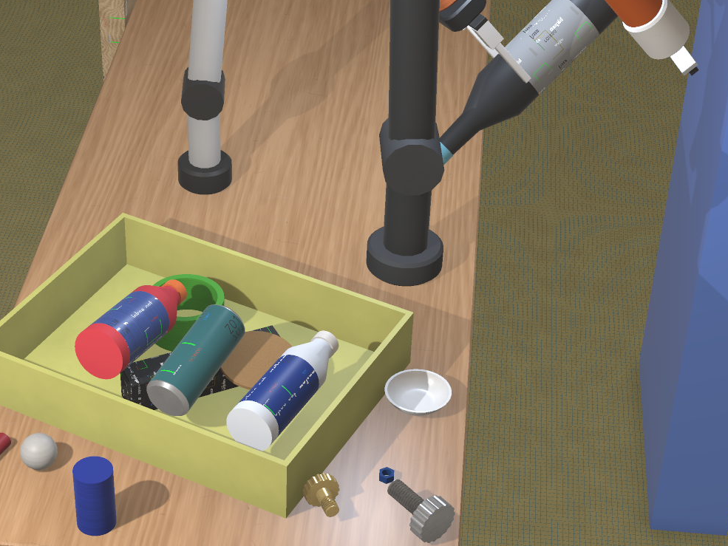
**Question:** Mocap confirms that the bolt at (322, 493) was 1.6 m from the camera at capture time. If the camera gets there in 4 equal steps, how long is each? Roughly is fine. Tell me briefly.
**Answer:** That would be 0.4 m.

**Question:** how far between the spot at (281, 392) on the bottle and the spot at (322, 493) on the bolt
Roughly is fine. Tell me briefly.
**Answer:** 0.1 m

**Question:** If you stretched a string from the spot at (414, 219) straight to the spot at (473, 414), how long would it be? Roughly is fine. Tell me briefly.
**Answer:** It comes to 1.1 m.

